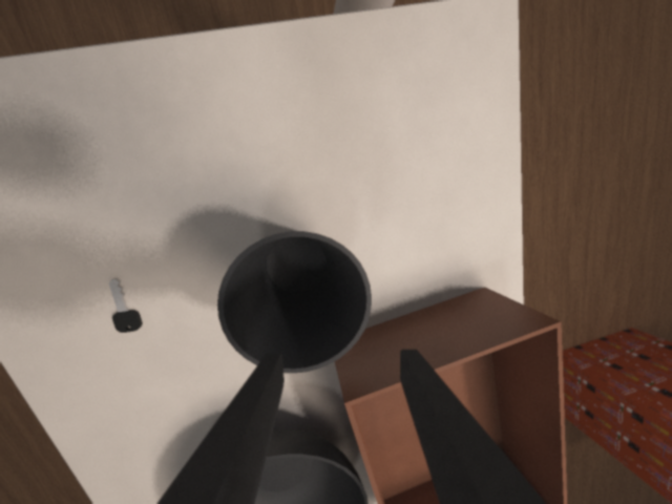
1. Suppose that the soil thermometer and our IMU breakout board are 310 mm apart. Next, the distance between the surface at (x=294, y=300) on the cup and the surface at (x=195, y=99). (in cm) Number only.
17.8
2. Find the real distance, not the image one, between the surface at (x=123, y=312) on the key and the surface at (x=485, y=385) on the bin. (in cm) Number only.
39.2
